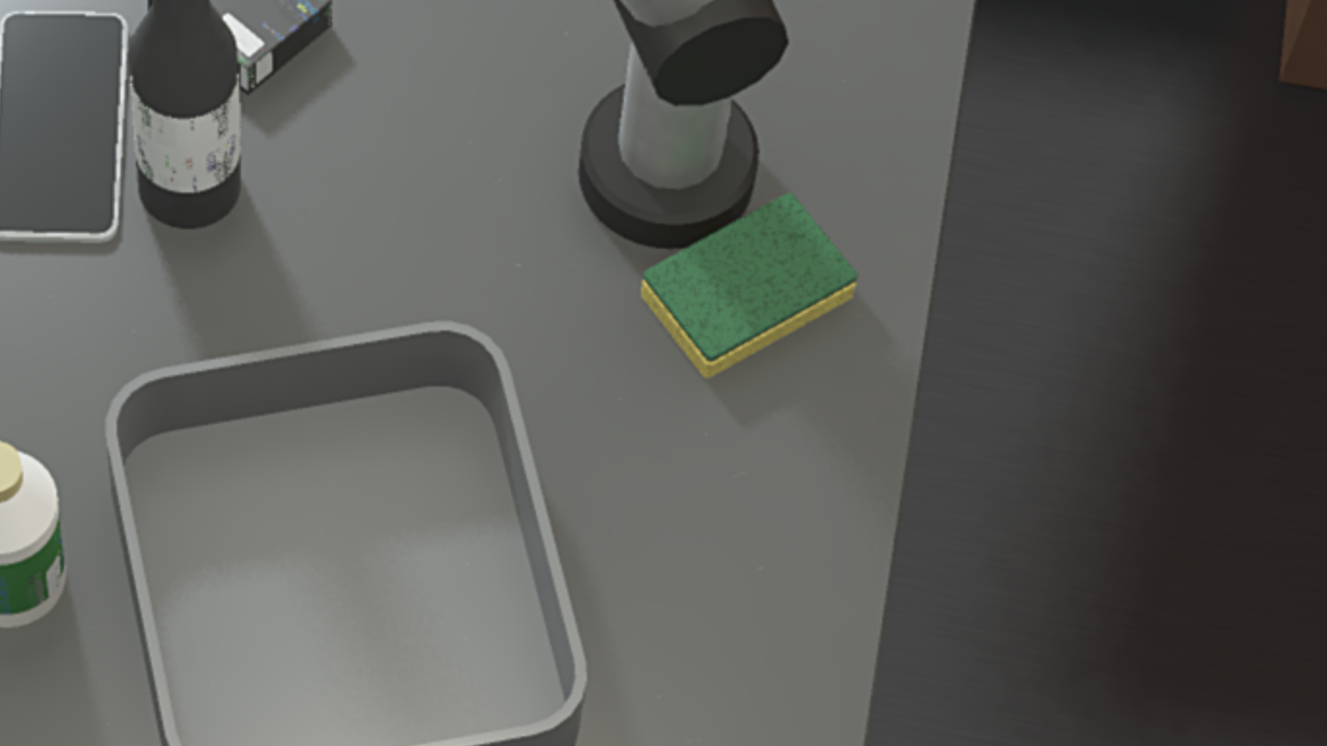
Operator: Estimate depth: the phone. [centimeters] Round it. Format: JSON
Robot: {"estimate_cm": 228}
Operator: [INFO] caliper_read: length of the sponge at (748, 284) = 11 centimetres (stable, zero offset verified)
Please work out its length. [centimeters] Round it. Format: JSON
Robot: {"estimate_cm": 11}
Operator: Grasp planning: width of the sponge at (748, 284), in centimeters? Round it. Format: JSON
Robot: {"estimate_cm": 7}
